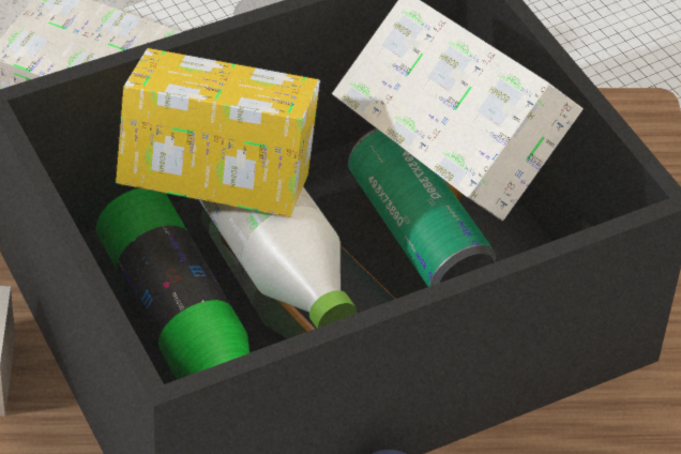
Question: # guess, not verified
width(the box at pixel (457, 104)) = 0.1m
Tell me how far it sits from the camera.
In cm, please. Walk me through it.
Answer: Actual span ~ 9.3 cm
Endpoints: (416, 158), (495, 48)
Span in pixels = sqrt((495 - 416)**2 + (158 - 48)**2) = 135 px
Focal length ~ 2100 px
Distance from the camera = focal length * actual span / span in pixels = 2100 * 9.3 / 135 = 144.7 cm
